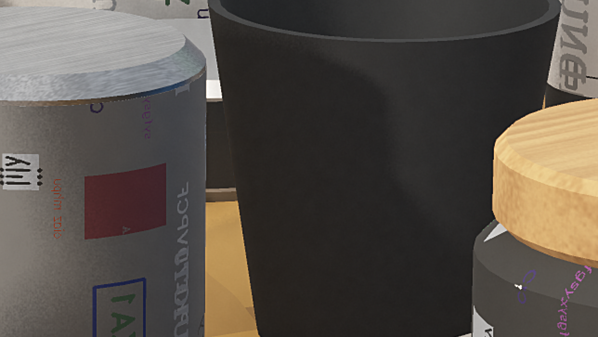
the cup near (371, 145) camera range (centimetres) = 95.2
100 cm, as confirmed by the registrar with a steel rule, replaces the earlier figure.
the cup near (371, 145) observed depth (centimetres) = 100
